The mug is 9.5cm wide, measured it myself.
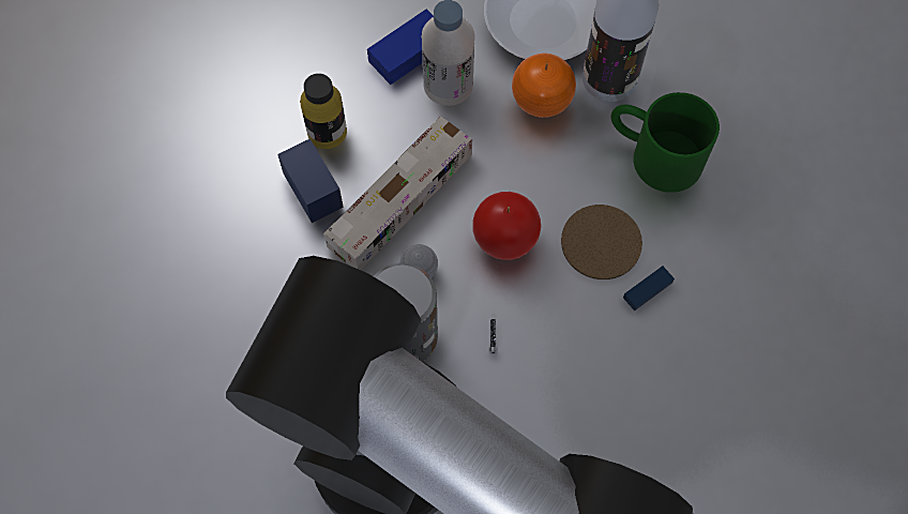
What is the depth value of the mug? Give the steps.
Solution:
Physical span = 9.5 cm (from the question)
Edge pixels: (634, 155), (716, 115)
Span in pixels = √((716 − 634)² + (155 − 115)²) = 91 px
Focal length ≈ 1130 px
Distance from the camera = focal length × physical span ÷ span in pixels = 1130 × 9.5 ÷ 91 = 118.0 cm
